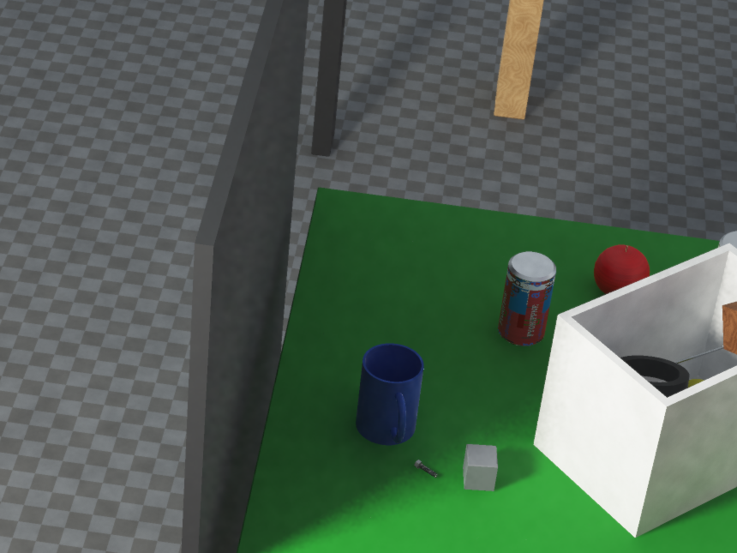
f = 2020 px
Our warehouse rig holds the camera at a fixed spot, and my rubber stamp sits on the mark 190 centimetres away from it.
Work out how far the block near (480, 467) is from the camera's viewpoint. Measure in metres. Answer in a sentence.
It's about 2.55 meters away.
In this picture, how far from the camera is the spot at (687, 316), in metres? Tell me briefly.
2.69 meters from the camera.
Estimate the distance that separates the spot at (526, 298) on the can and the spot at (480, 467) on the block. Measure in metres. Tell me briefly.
Somewhere around 0.3 meters.
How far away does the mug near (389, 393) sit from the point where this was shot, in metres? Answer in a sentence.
That's 2.58 meters.
